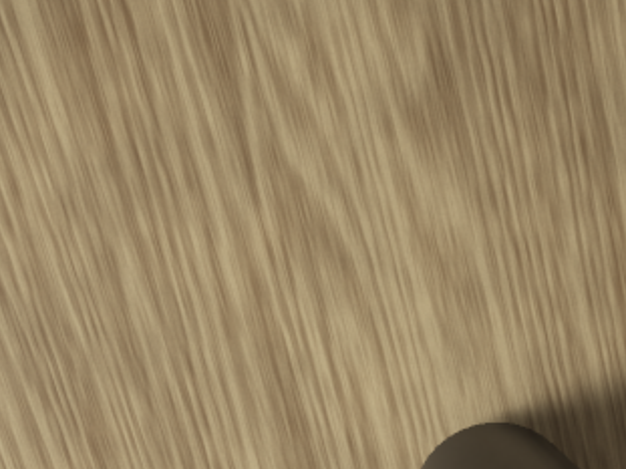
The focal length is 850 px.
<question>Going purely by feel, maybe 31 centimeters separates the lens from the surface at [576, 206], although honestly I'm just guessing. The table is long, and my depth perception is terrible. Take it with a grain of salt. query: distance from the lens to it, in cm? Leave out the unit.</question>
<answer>24.5</answer>
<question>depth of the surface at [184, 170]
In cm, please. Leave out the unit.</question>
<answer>25</answer>
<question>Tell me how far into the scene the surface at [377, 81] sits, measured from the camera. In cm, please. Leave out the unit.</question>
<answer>24.5</answer>
